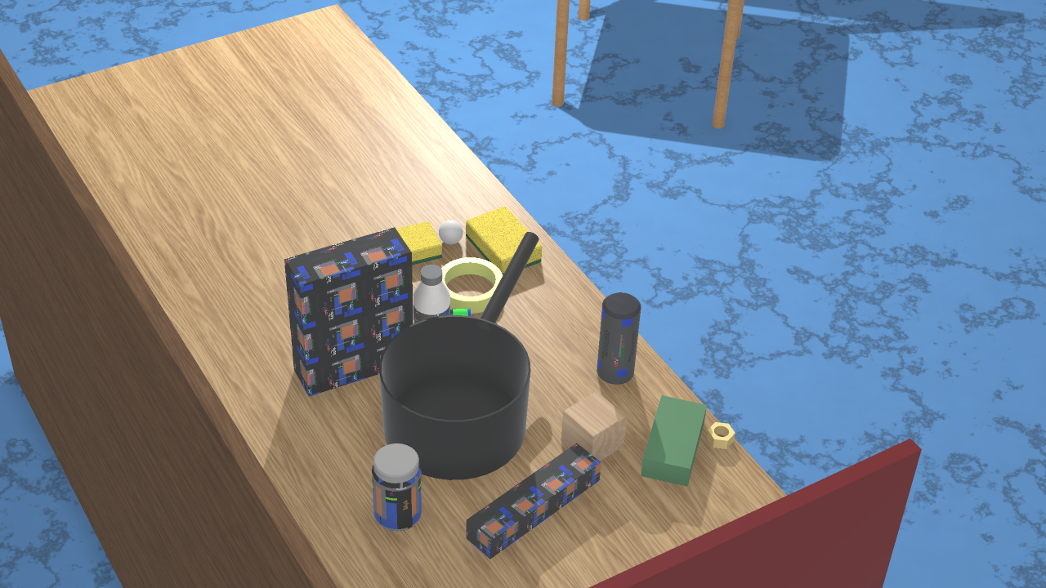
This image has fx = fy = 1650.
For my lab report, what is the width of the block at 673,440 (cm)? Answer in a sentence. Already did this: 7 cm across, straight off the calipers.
It's 7 cm, as stated.

